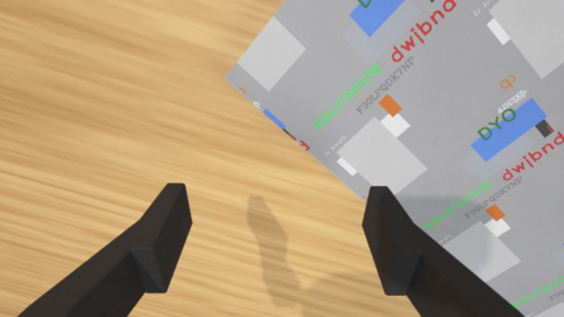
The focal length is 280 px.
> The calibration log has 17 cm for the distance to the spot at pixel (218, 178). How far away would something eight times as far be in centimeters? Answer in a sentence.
It works out to 136 cm.
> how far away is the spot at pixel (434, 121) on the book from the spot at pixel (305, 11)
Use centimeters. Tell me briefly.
Straight line: 7.5 cm.
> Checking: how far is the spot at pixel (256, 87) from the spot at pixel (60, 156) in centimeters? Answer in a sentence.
I get 13.2 cm.
